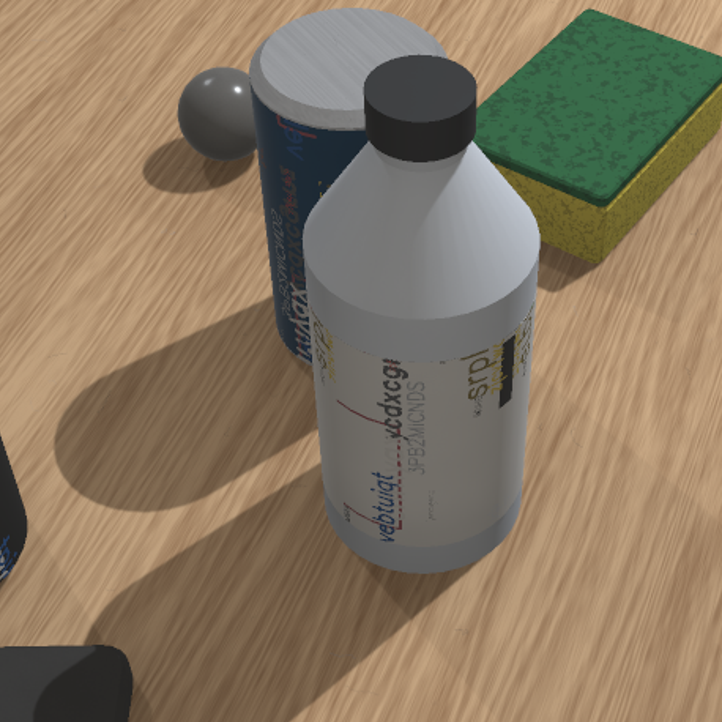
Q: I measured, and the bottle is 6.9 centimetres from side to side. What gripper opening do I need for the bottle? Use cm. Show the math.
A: Real span = 6.9 cm (your figure)
So the width is 6.9 cm.
